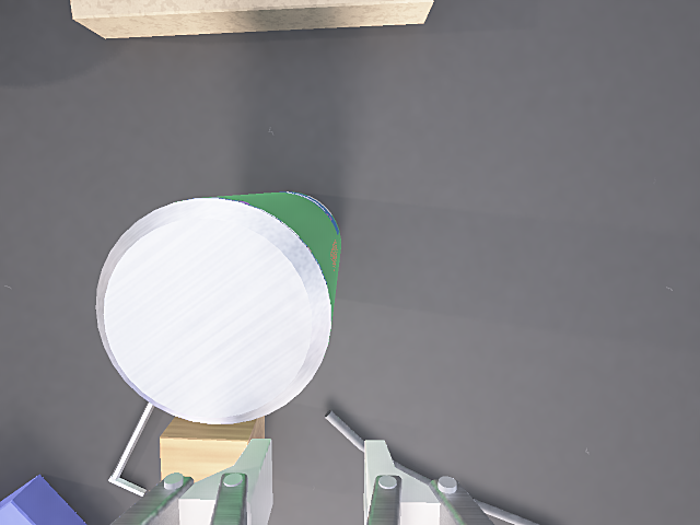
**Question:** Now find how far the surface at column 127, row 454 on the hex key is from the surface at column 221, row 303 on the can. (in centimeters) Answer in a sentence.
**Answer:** The segment joining the surface at column 221, row 303 on the can and the surface at column 127, row 454 on the hex key has a length of 20.6 cm.

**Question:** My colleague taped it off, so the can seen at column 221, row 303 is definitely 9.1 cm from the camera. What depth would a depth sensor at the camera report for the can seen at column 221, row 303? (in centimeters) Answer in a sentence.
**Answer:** The can seen at column 221, row 303 has a depth from the camera of 9.1 cm.

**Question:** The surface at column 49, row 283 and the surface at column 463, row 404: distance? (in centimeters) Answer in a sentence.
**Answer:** A straight line from the surface at column 49, row 283 to the surface at column 463, row 404 would be 23.7 cm long.

